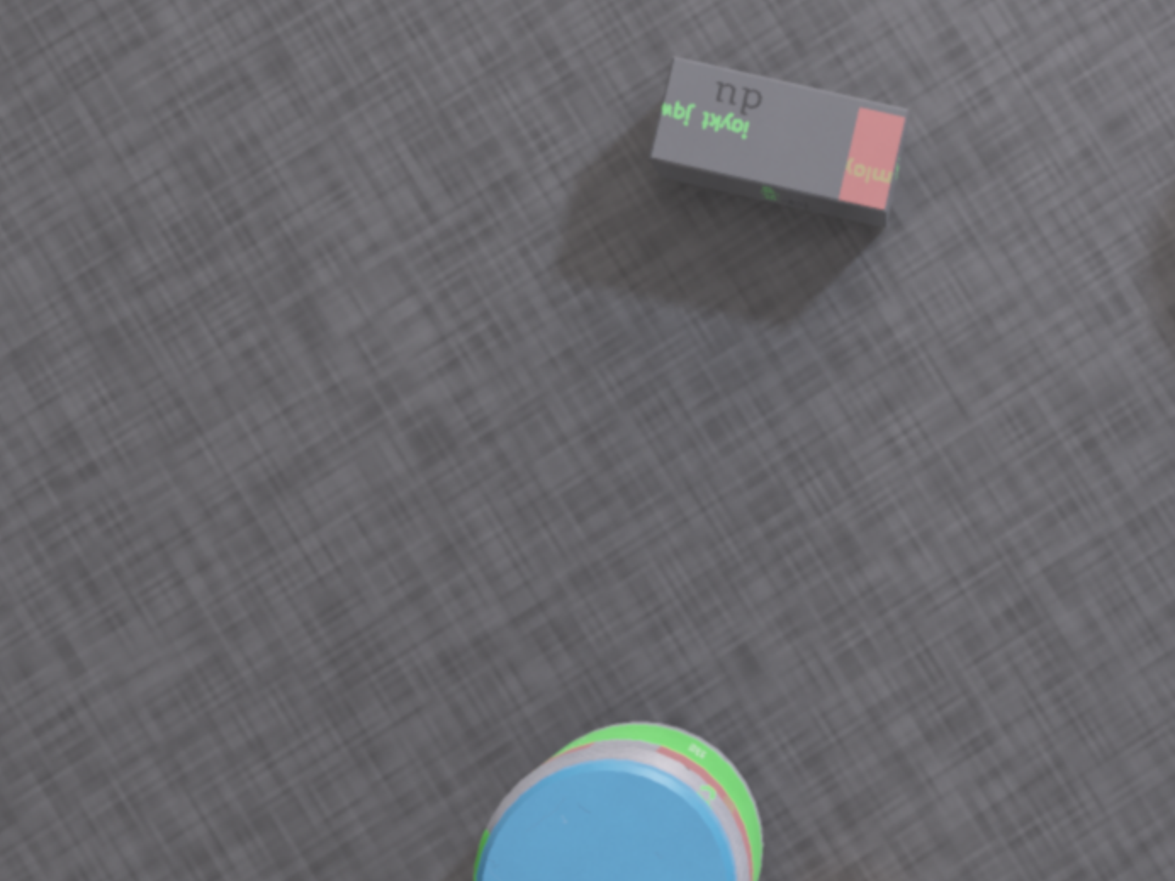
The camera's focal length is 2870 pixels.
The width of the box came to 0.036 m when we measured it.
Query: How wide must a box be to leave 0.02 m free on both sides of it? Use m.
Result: 0.076 m.
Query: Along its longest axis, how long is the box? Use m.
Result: 0.074 m.
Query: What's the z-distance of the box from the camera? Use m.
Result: 0.868 m.
